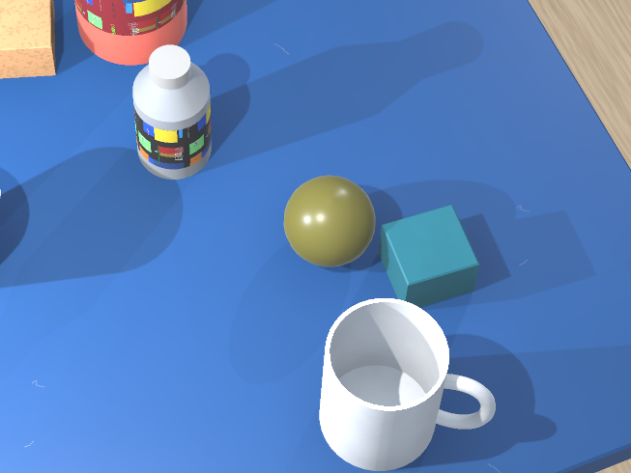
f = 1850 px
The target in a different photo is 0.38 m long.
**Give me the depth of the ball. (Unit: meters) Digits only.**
1.31

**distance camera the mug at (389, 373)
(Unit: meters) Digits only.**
1.31

